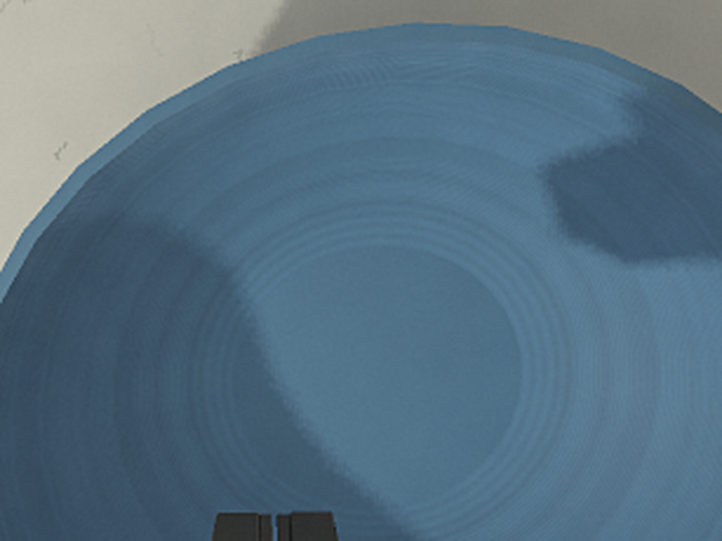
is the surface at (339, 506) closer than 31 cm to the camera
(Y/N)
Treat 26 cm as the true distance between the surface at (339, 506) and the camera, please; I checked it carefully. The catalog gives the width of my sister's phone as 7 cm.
Y
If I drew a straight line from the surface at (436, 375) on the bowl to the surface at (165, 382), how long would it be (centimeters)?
8 cm
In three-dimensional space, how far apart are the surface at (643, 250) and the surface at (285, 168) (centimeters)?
9 cm
